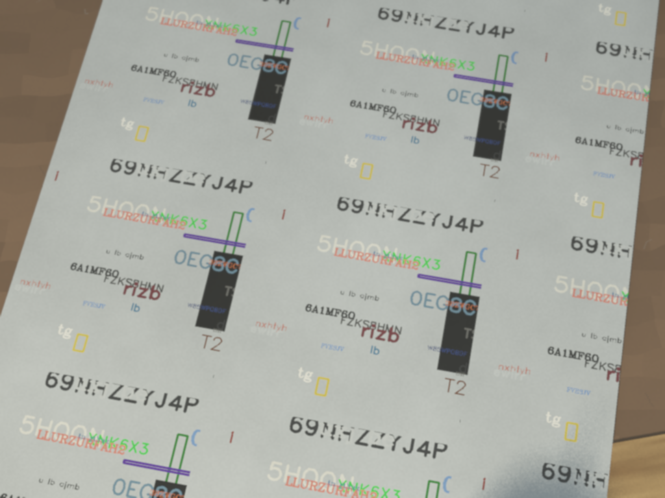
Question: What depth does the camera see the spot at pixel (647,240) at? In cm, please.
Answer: about 46.4 centimetres

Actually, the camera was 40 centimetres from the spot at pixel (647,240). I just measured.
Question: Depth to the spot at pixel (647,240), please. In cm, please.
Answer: 40 centimetres

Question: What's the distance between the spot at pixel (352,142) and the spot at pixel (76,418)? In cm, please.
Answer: about 12 centimetres

